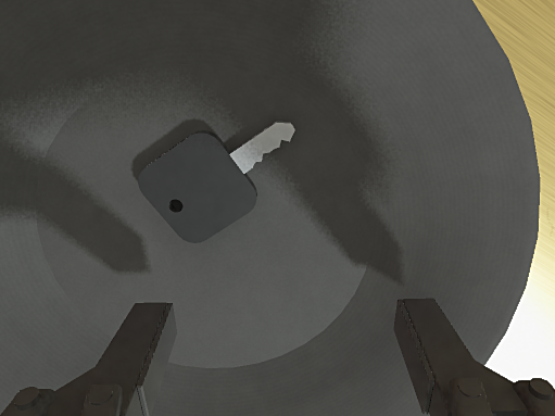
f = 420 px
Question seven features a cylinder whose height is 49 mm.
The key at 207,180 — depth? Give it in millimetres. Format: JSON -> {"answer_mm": 117}
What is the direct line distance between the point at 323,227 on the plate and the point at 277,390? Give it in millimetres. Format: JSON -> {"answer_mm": 61}
